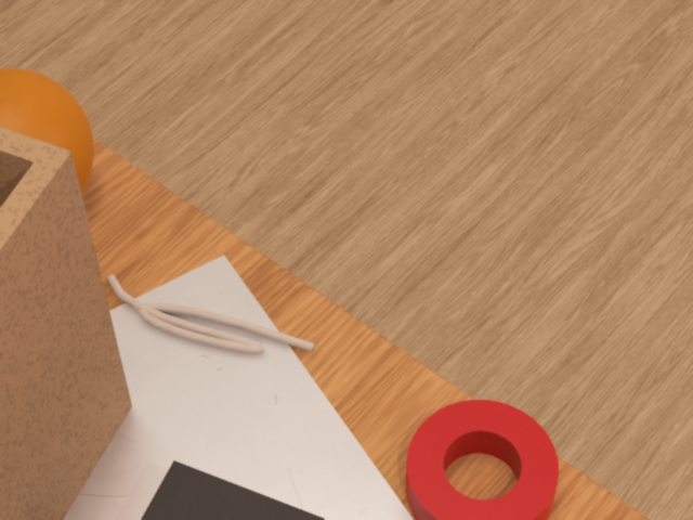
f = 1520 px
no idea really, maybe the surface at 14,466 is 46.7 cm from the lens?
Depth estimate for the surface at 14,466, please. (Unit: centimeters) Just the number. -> 56.8
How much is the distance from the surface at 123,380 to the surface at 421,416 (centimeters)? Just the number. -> 12.9
